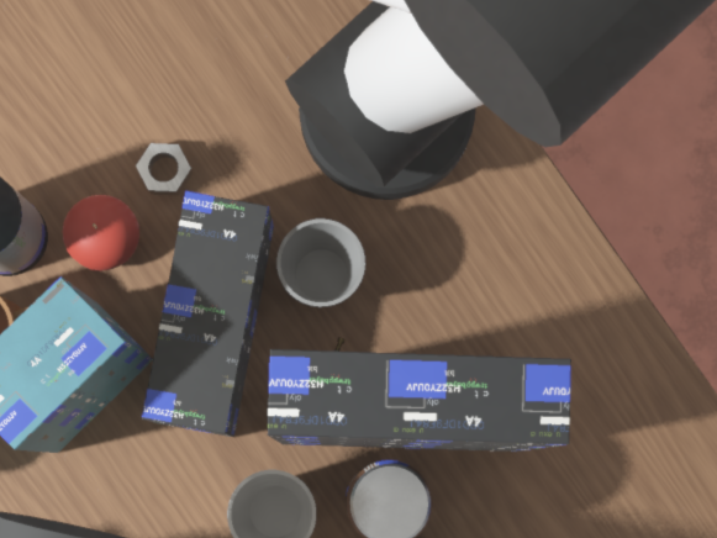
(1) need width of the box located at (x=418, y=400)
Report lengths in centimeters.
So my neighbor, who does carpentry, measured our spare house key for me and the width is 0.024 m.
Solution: Just about 6 centimetres.
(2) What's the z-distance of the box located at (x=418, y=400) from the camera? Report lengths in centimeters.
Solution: About 99.3 centimetres.
